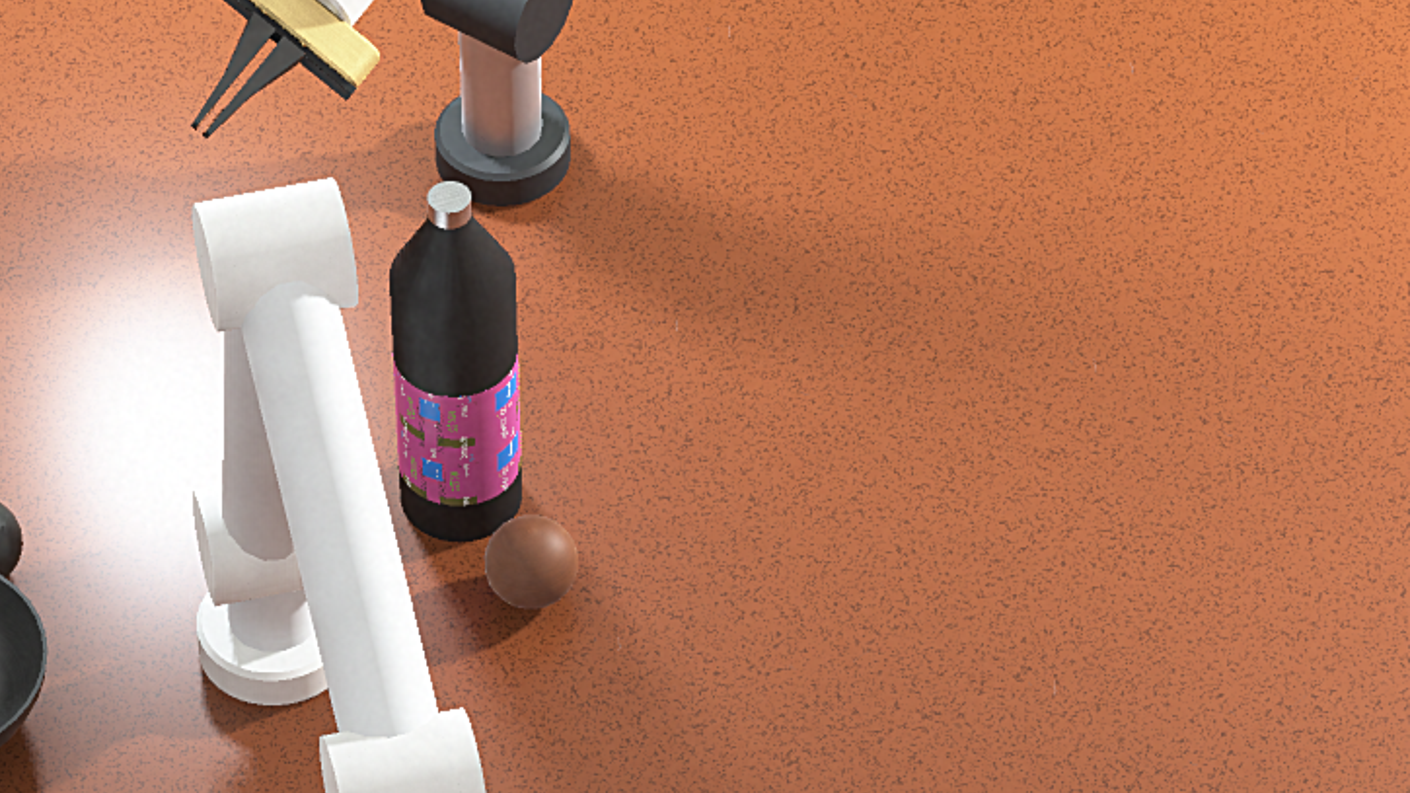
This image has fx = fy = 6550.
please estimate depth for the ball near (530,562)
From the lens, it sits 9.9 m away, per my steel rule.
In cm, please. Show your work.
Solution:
Distance = 990.0 cm (as stated)
So the depth is 990.0 cm.
